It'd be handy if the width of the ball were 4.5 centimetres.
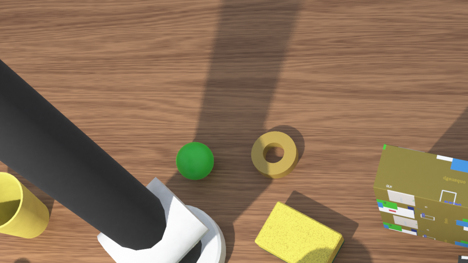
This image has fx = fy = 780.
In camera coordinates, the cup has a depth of 114.1 centimetres.
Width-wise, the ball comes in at 5.5 centimetres.
